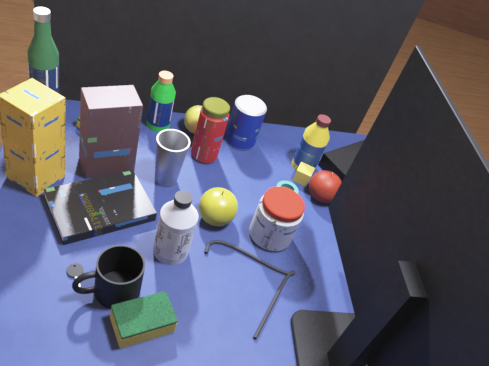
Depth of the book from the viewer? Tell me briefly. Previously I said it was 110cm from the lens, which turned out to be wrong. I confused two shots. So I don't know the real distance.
95cm or so.
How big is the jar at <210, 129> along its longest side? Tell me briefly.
It's about 14.9cm long.
